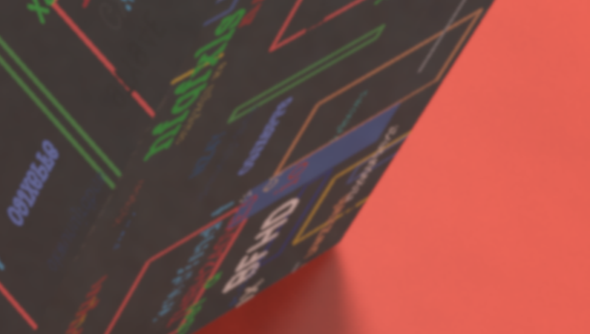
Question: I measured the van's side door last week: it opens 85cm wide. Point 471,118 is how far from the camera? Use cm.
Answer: About 69.5 centimeters.

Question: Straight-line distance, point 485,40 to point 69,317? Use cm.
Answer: About 14.9 centimeters.

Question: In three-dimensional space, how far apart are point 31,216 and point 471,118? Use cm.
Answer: About 14.9 centimeters.

